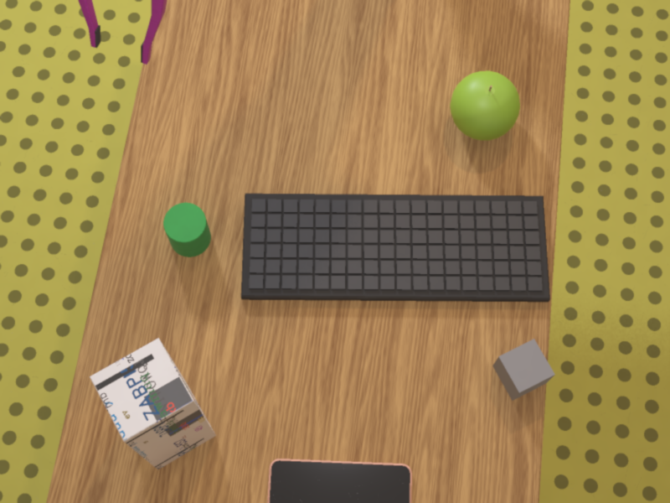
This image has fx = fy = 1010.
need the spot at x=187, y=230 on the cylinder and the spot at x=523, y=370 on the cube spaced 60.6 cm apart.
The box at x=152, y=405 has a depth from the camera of 94 cm.
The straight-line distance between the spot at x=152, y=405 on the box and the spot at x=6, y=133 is 151.6 cm.
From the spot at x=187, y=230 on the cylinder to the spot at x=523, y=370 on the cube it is 40.8 cm.
